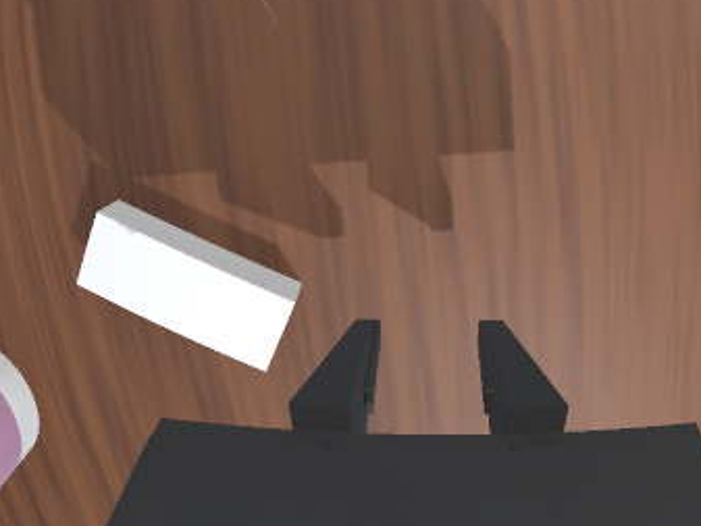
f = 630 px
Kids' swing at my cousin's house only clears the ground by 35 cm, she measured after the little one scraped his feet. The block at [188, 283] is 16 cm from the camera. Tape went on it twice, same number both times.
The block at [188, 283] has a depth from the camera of 16 cm.
